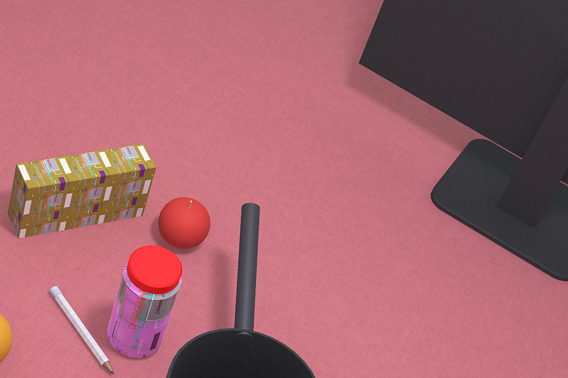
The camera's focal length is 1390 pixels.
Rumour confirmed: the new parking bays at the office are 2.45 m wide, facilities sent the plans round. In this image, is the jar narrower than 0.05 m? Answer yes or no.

no

